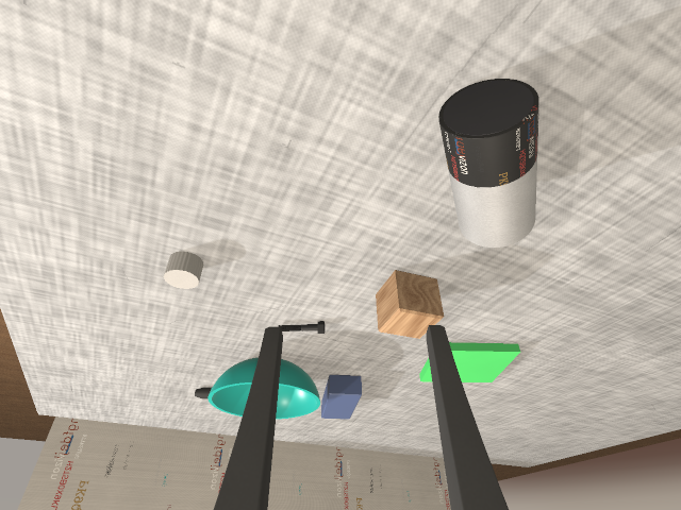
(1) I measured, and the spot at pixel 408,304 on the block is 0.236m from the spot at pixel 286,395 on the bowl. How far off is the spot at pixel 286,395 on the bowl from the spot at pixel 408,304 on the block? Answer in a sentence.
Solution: In the real scene, the spot at pixel 408,304 on the block and the spot at pixel 286,395 on the bowl are separated by 0.236m, point to point.
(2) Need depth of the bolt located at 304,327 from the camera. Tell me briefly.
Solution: The depth of the bolt located at 304,327 is 0.349m.
